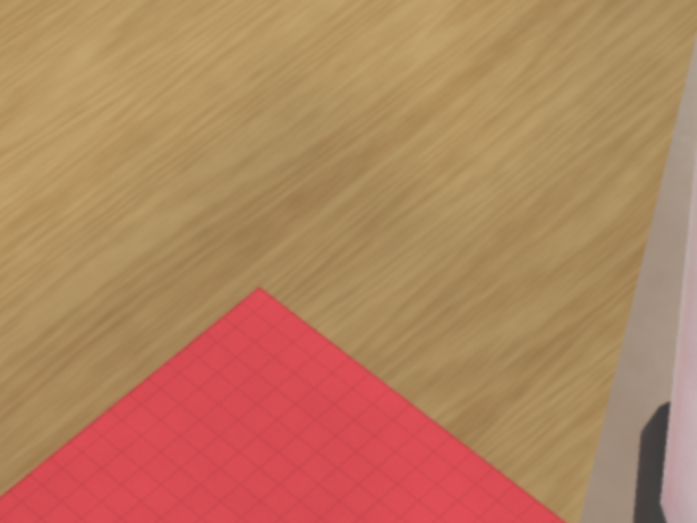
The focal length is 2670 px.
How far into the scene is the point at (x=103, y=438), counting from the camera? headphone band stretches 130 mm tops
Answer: 837 mm.
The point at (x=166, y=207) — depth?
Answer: 1856 mm.
